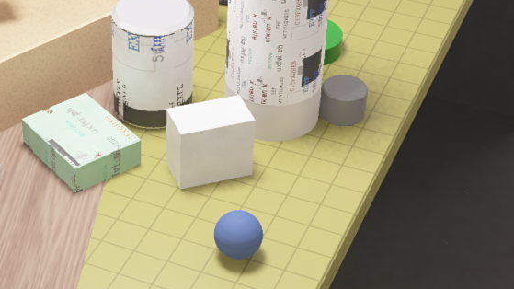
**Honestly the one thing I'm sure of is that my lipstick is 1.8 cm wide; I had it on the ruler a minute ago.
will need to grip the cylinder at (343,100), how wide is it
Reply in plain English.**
Around 4 cm, I'd say.

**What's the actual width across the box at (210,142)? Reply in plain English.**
I'd say 7.6 cm.

